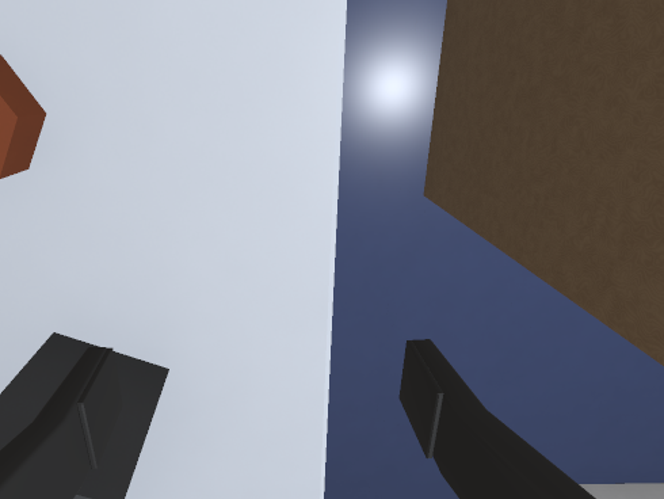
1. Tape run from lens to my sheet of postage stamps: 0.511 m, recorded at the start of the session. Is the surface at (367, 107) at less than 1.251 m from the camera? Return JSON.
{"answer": true}
